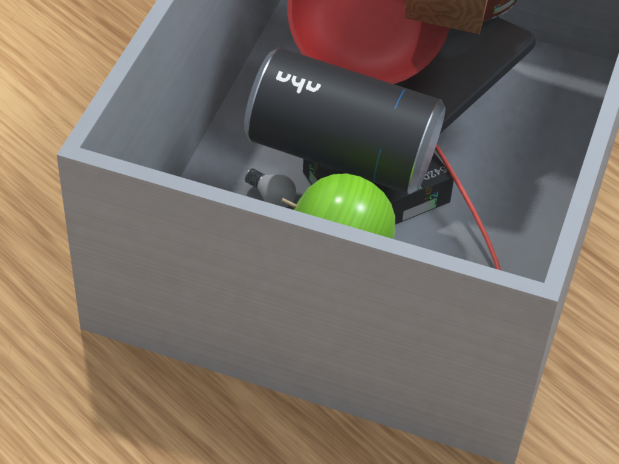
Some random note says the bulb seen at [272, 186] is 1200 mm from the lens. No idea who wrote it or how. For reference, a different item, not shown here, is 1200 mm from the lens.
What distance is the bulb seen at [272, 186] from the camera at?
1052 mm
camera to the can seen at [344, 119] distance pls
964 mm
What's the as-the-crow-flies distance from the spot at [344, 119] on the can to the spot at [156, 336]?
187 mm
